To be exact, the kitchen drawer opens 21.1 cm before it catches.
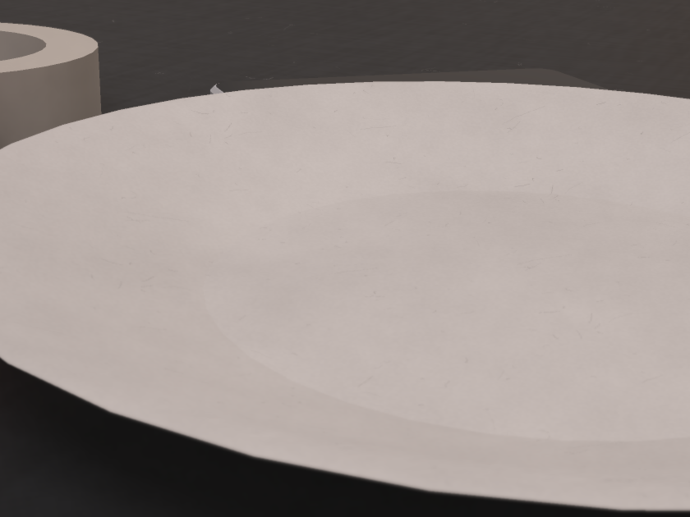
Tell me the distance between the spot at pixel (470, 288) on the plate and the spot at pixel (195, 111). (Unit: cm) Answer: 10.5
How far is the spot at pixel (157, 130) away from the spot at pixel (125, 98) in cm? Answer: 13.2
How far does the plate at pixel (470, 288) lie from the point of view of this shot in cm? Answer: 23
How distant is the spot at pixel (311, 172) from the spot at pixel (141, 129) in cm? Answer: 4.4
